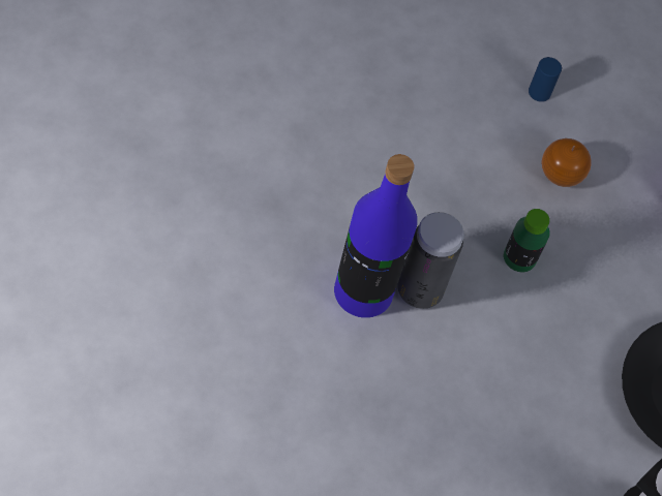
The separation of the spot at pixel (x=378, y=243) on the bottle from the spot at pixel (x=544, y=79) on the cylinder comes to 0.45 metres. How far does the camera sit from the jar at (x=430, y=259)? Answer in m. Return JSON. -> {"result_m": 1.84}
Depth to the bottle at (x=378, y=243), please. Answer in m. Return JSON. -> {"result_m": 1.78}
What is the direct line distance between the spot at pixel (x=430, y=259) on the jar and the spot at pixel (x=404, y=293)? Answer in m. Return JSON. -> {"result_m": 0.11}
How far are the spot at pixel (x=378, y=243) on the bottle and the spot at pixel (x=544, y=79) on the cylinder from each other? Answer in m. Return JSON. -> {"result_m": 0.45}
